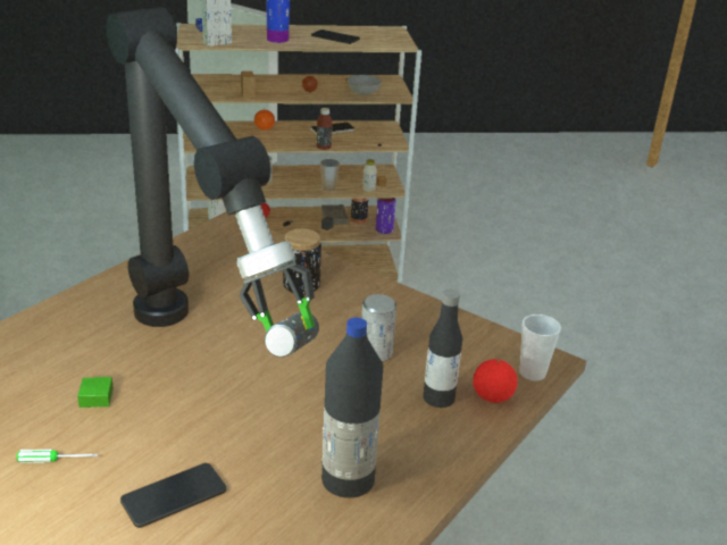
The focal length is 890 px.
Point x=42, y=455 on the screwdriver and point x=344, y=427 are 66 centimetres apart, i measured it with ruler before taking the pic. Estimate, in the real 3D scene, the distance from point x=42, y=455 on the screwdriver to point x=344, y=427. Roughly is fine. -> 66 centimetres
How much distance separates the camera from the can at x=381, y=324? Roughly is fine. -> 221 centimetres
